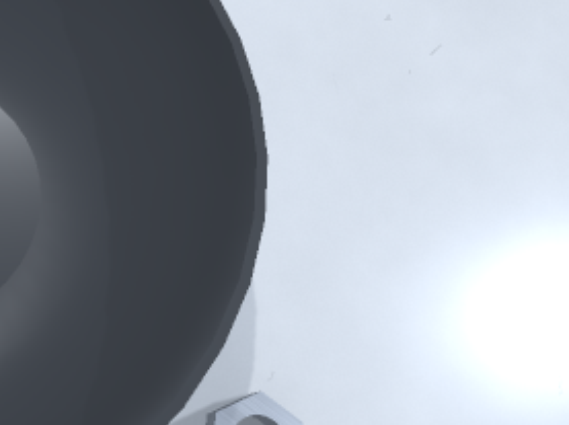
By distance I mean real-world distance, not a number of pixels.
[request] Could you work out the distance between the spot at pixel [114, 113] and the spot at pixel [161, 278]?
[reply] 0.056 m.
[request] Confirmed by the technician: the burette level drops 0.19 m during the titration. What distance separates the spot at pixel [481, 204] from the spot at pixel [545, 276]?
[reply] 0.032 m.
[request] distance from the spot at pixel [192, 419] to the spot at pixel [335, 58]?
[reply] 0.134 m.
